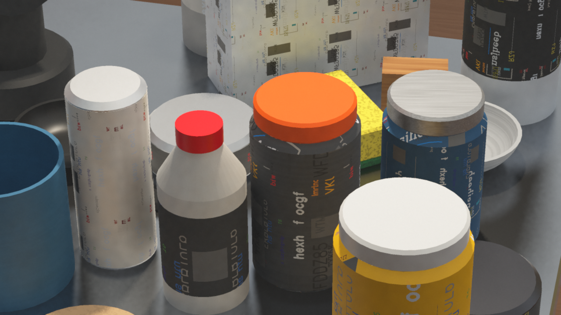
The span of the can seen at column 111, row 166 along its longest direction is 140 mm.
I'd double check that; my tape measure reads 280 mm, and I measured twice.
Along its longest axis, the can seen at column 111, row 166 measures 280 mm.
